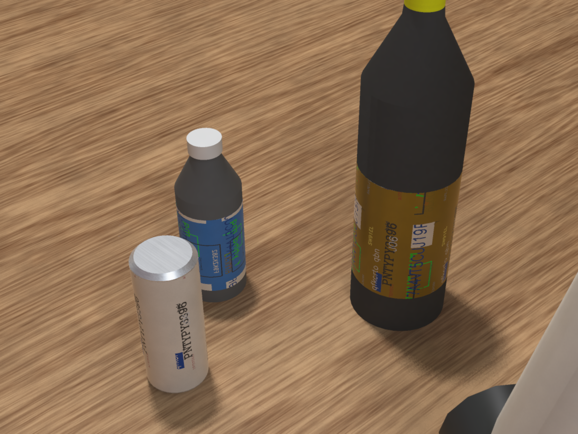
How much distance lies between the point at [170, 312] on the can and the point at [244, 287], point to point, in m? 0.172 m.
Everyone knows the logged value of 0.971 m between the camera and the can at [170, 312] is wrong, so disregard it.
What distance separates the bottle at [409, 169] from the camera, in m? 0.668 m.
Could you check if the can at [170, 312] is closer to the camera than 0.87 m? Yes.
